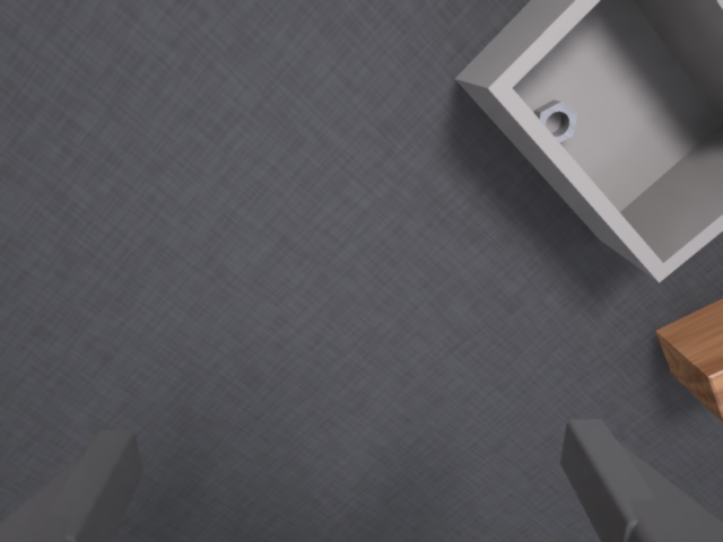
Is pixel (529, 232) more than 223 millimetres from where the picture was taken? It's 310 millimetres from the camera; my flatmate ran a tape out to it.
Yep.
